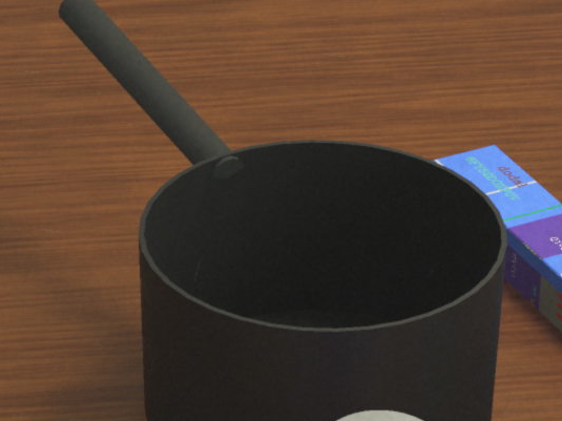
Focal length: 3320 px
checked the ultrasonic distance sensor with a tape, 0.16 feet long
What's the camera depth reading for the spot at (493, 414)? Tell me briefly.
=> Estimated at 6.1 feet.
